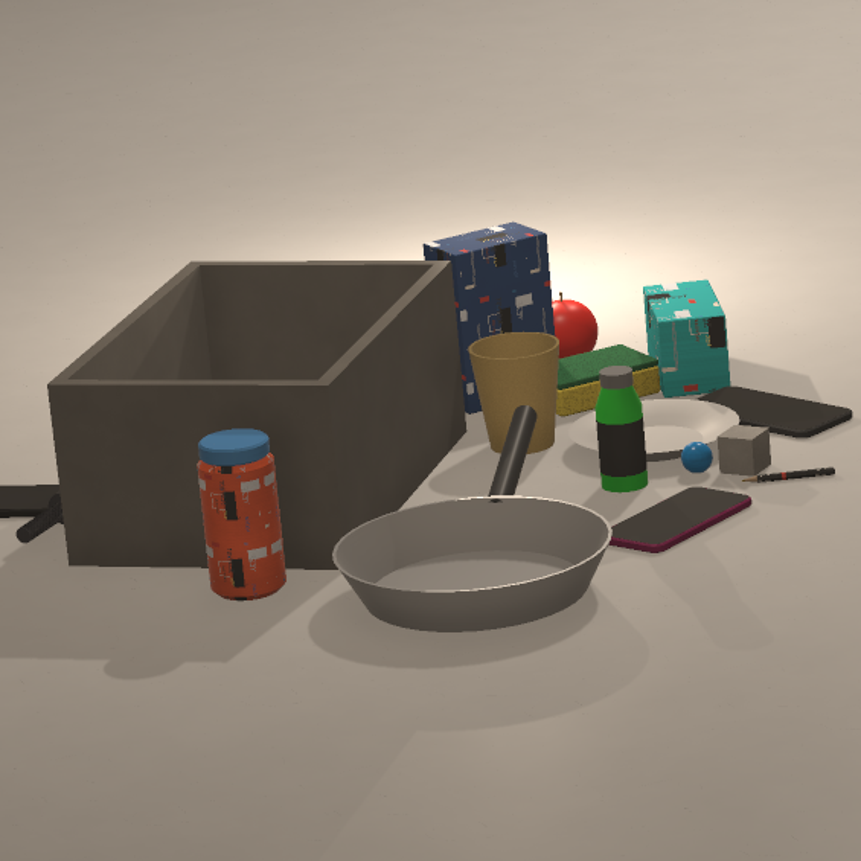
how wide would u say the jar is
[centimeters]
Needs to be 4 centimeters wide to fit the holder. Probably around 7 centimeters.
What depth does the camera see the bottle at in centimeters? I'd say 405 centimeters.
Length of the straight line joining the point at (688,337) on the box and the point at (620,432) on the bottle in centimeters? The distance is about 28 centimeters.
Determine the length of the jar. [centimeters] It's 15 centimeters long.
